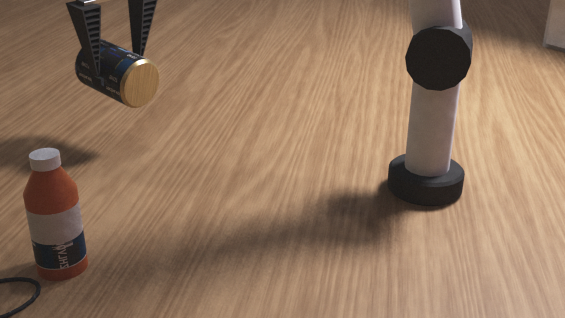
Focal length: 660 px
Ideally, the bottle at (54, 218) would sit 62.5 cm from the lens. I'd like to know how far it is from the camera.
About 68.1 cm from the camera.
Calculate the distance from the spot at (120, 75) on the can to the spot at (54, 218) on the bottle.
Looks like 29.6 cm.
